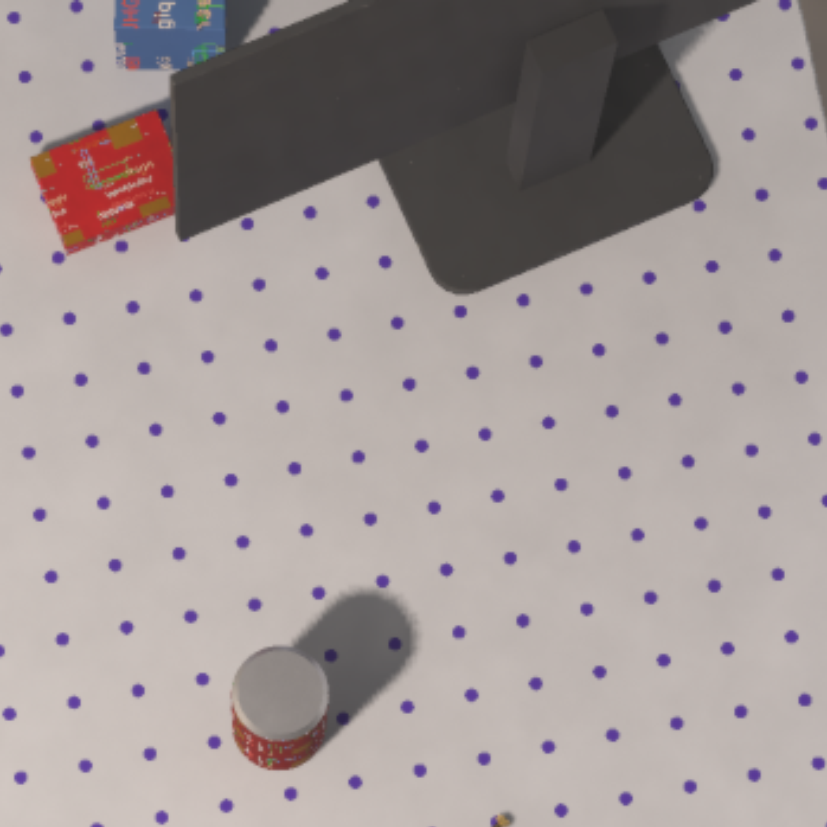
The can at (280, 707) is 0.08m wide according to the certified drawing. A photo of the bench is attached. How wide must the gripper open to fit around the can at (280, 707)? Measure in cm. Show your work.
Physical span ~ 8.0 cm (given)
There's nothing to calculate: the width is 8.0 cm.
